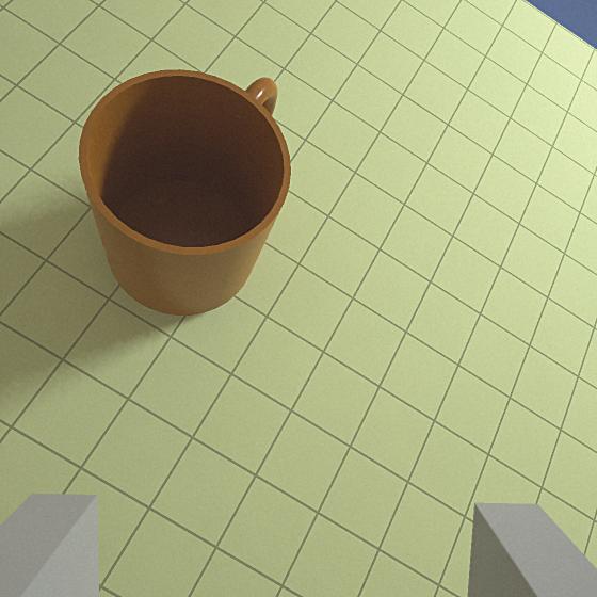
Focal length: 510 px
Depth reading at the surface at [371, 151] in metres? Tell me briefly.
The surface at [371, 151] sits 0.343 metres from the camera.
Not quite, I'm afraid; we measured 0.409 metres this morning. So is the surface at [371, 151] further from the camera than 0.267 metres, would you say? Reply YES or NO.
YES
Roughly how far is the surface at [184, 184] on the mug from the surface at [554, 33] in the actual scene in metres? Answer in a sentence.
The segment joining the surface at [184, 184] on the mug and the surface at [554, 33] has a length of 0.4 metres.
